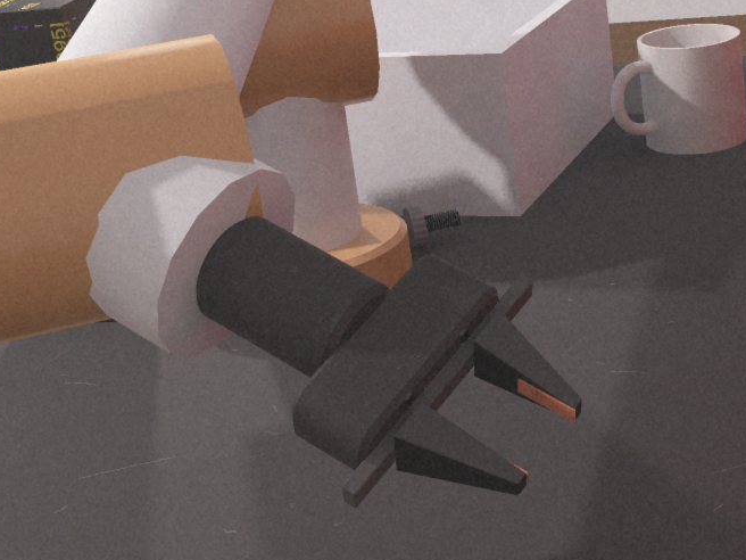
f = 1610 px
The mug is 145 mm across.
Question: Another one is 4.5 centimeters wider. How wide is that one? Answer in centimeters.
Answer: 19 centimeters

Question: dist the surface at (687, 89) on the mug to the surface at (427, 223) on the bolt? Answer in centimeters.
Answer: 34.3 centimeters

